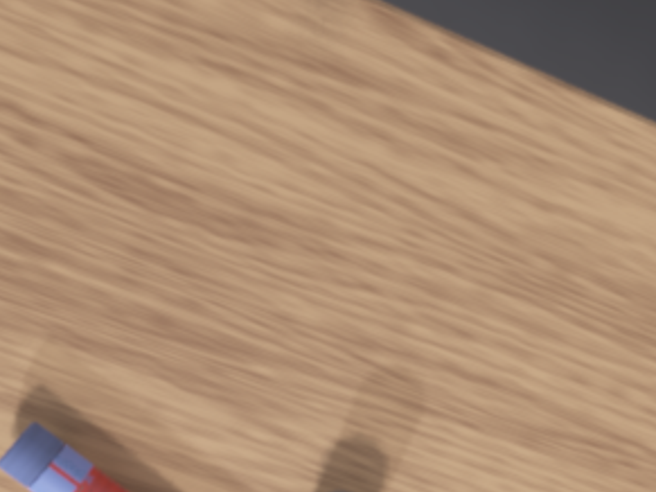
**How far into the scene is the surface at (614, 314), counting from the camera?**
28.5 cm.

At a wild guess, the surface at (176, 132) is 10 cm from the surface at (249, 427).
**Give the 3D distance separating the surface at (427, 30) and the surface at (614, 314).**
11.6 cm.

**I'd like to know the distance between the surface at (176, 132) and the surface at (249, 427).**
10.2 cm.

